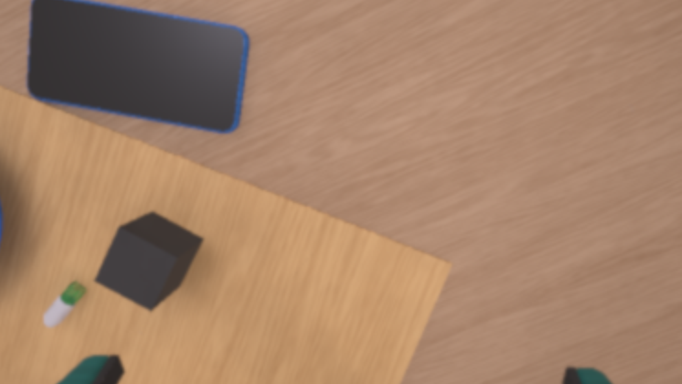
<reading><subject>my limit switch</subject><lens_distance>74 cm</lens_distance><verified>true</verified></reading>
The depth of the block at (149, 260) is 34.2 cm.
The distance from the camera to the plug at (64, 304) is 39.6 cm.
